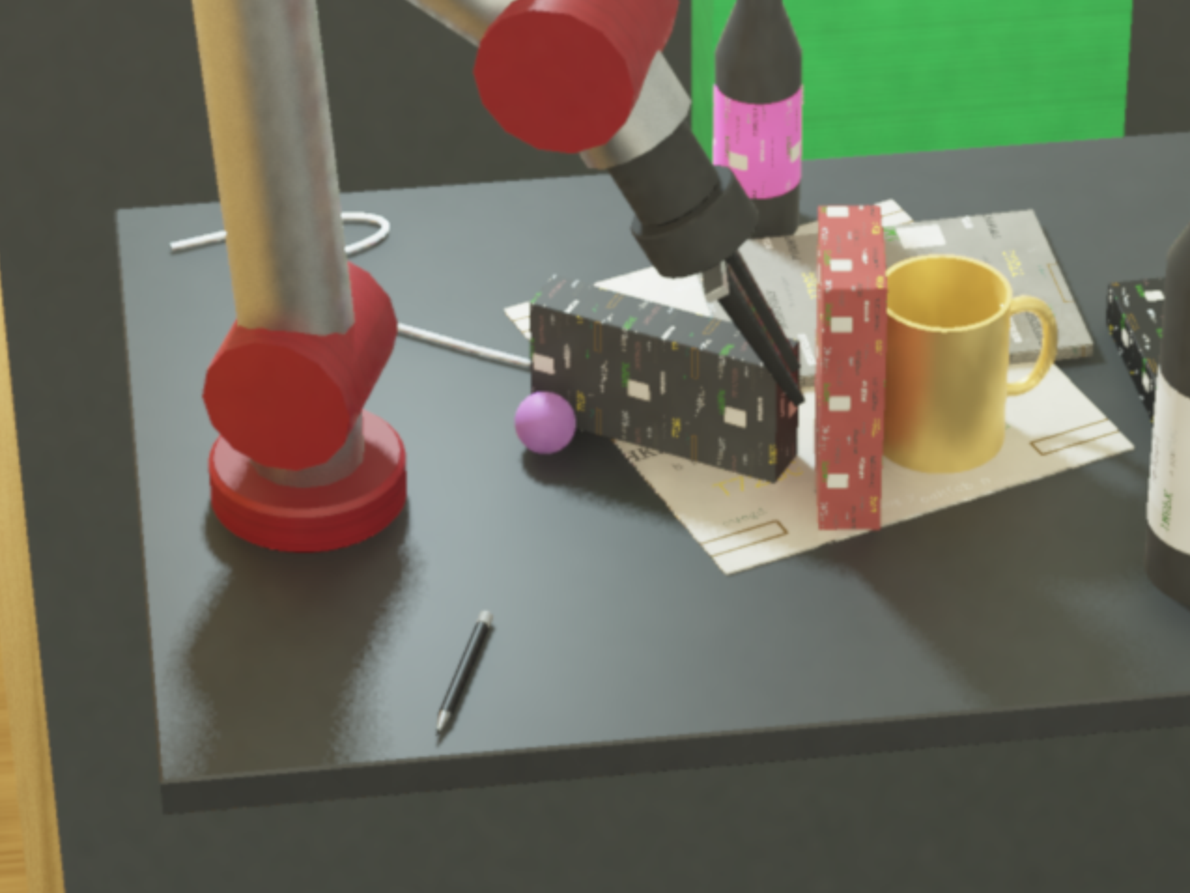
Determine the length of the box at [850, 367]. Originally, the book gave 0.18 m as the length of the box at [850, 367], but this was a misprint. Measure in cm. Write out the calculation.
Depth: about 308.6 cm
Opposite edges: (847, 530), (853, 207)
Apparent size = sqrt((853 - 847)^2 + (530 - 207)^2) = 323 px
Focal length: about 4850 px
True size = depth * apparent size / focal length = 308.6 * 323 / 4850 = 20.6 cm
